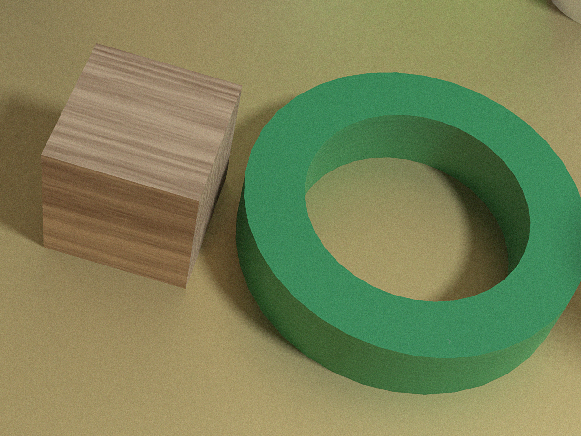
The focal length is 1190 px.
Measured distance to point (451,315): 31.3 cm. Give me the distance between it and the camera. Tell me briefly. You said it's 31.3 cm.
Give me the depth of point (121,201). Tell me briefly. The camera is 30.4 cm from point (121,201).
